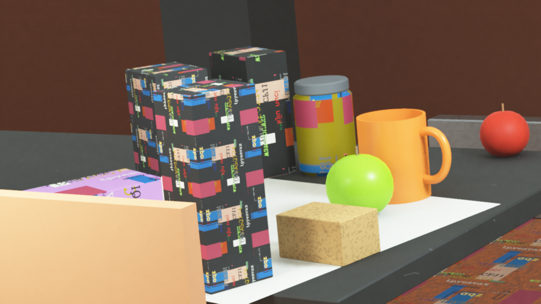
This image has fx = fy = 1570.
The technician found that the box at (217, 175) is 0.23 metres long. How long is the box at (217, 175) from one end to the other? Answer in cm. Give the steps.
Real span = 23.0 cm (given)
Answer: 23.0 cm
